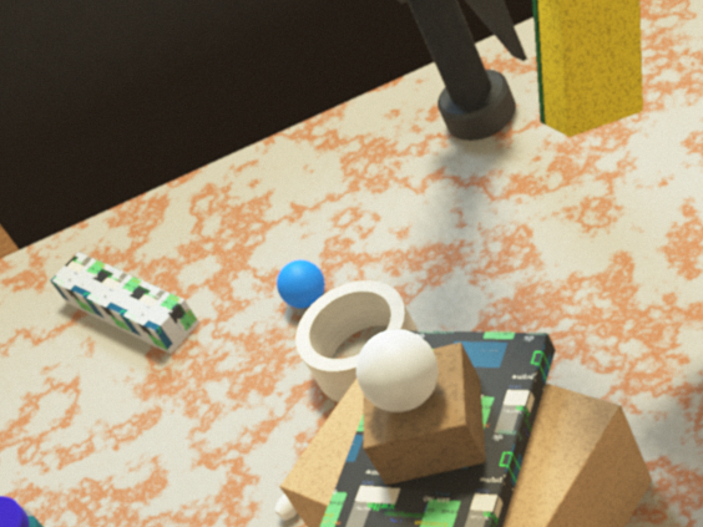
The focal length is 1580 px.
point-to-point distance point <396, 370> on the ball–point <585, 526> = 186 millimetres
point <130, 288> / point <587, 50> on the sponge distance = 587 millimetres
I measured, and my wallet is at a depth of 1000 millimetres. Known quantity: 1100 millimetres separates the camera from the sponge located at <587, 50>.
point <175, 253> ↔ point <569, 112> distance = 583 millimetres
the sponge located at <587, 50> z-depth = 1100 millimetres
